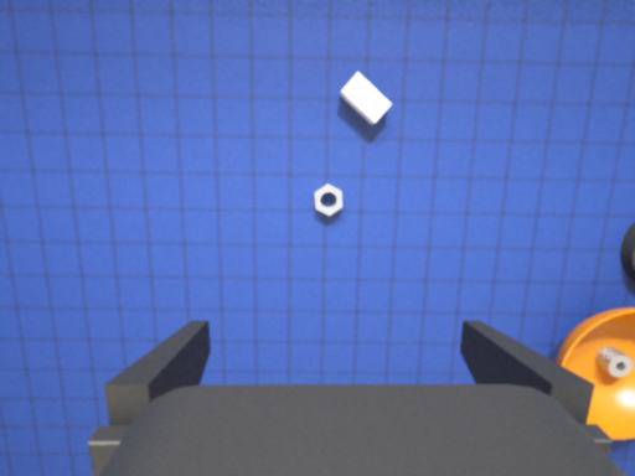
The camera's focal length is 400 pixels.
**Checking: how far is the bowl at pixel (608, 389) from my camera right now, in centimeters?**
It's roughly 44.1 cm from the lens.

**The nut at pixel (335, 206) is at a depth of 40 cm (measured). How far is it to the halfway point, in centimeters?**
It works out to 20 cm.

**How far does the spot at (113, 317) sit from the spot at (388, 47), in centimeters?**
40.3 cm

